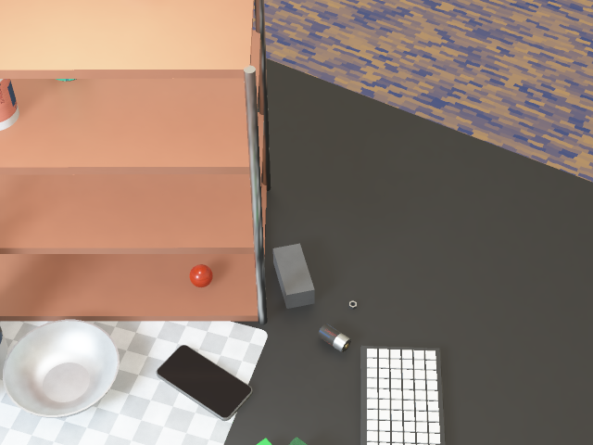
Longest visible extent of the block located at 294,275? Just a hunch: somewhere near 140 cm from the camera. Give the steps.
Distance ≈ 175.1 cm
Endpoints: (285, 247), (302, 305)
Size in pixels = sqrt((302 - 285)^2 + (305 - 247)^2) = 60 px
Focal length ≈ 1020 px
True size = distance * size in pixels / focal length = 175.1 * 60 / 1020 = 10.3 cm
